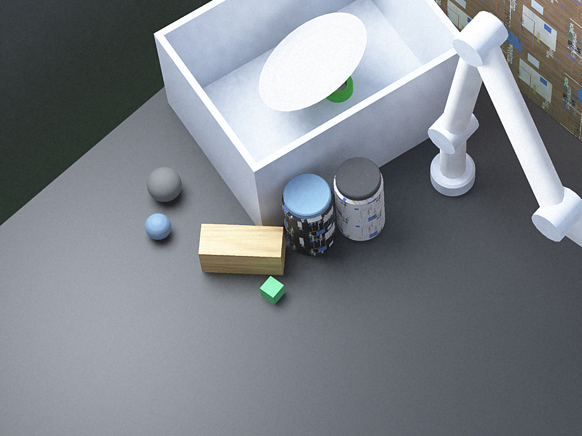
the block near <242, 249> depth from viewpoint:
3.65m
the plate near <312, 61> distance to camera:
3.73m
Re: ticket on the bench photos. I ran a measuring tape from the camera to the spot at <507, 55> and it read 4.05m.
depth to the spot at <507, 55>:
4.05m
